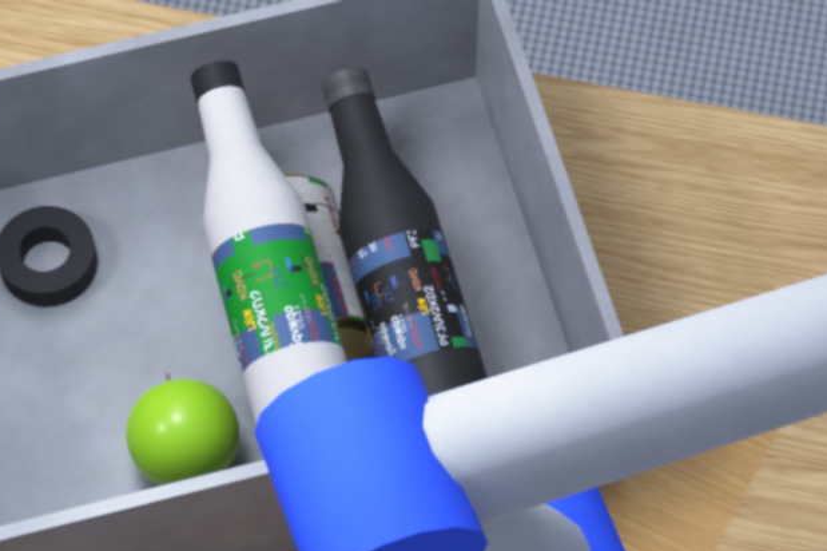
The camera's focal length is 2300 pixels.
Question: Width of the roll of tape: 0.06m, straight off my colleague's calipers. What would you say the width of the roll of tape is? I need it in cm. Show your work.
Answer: Actual size ~ 6.0 cm (from the question)
Answer: 6.0 cm
